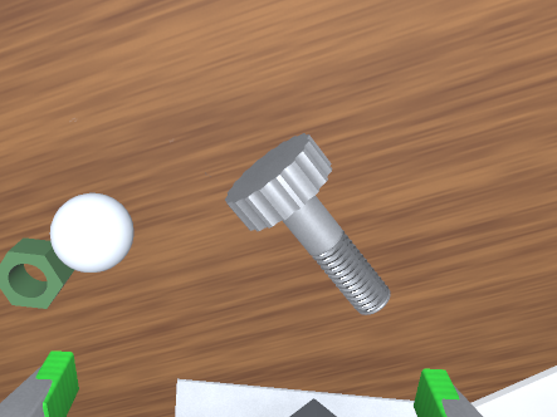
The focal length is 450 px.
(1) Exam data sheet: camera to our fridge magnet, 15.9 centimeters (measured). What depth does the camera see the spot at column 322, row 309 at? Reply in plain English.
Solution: Estimated at 20.8 centimeters.
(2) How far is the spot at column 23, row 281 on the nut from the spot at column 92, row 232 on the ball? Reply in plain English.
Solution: My estimate is 5.9 centimeters.
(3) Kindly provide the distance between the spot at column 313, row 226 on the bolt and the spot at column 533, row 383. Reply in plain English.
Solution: The distance is about 14.3 centimeters.
